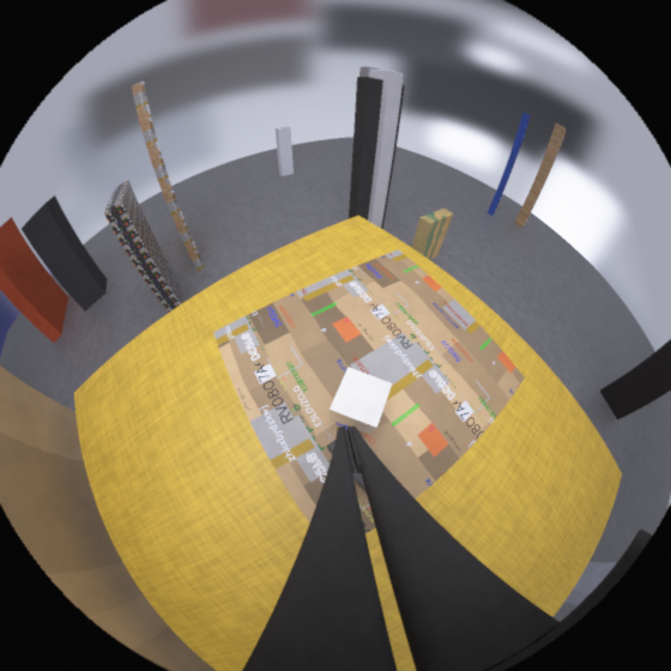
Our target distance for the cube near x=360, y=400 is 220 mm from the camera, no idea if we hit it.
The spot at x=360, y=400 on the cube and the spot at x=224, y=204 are 2607 mm apart.
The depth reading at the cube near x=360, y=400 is 224 mm.
